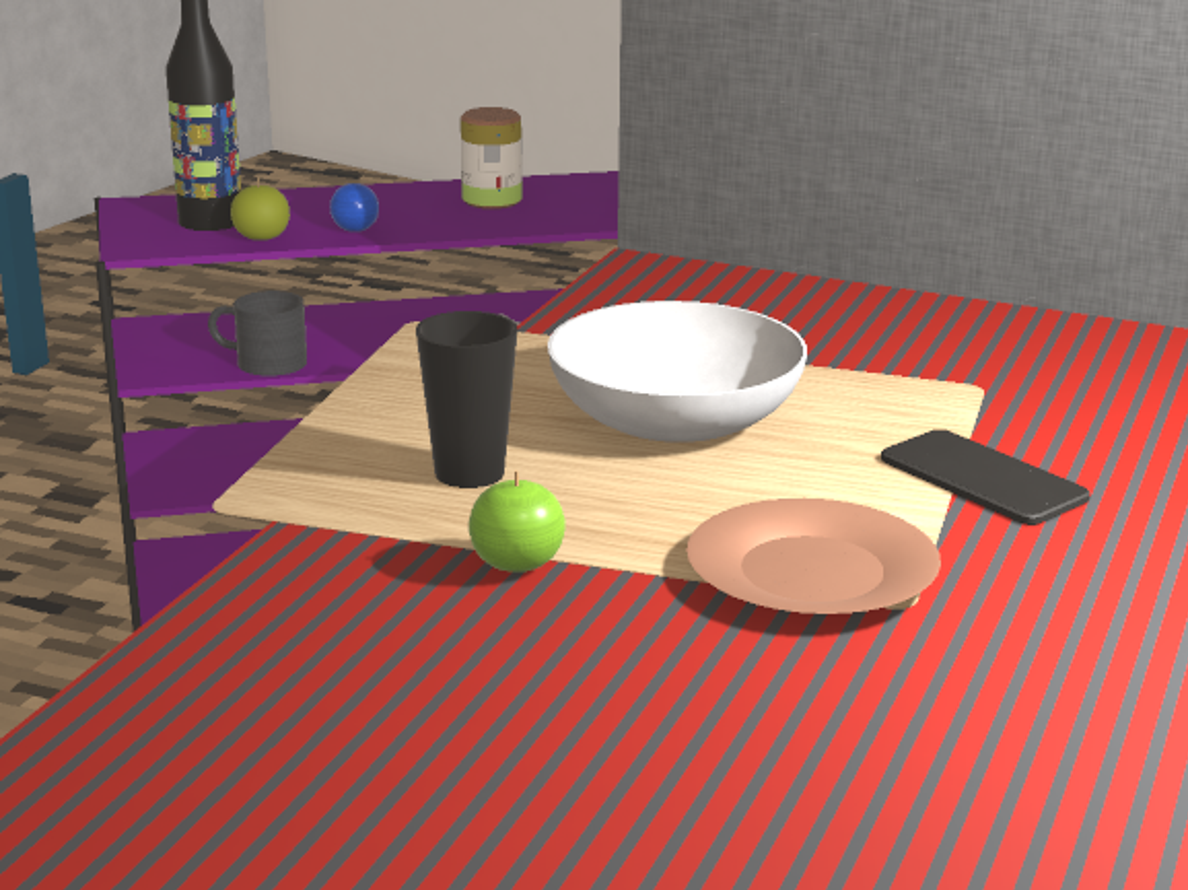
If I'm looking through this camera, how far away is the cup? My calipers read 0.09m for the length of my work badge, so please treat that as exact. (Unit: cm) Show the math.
Actual size ≈ 5.9 cm
Edge pixels: (425, 399), (509, 399)
Apparent size = 509 - 425 = 84 px
Focal length ≈ 2060 px
Depth = focal length · actual size / apparent size = 2060 · 5.9 / 84 = 144.7 cm
